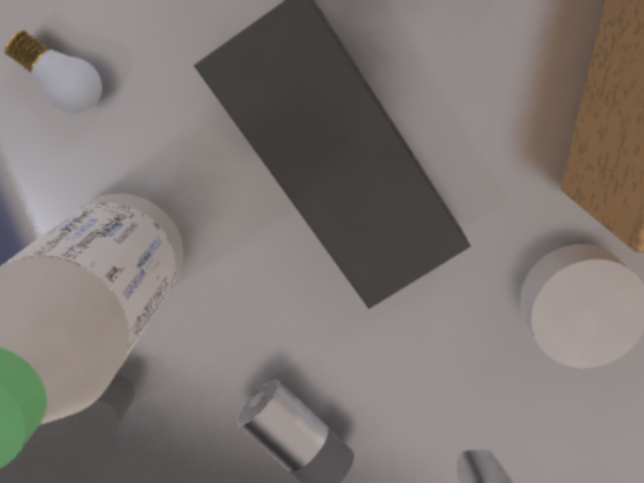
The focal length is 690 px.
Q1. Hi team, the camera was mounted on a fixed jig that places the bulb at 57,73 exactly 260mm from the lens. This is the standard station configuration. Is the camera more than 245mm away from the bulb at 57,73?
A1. Yep

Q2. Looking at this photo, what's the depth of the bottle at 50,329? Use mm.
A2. About 197mm

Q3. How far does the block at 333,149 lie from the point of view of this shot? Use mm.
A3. About 258mm

